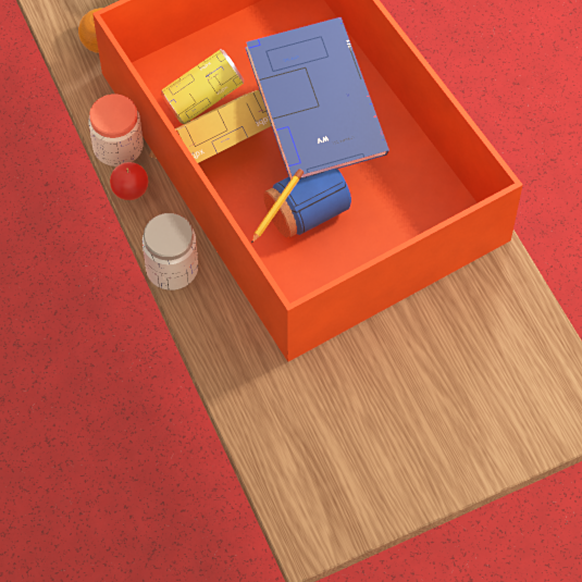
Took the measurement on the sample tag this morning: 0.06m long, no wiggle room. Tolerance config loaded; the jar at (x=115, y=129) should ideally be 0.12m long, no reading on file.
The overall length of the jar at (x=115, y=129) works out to 0.11m.
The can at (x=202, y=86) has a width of 0.07m.
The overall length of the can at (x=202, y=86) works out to 0.12m.
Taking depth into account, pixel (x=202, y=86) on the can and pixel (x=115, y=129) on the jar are 0.15m apart.
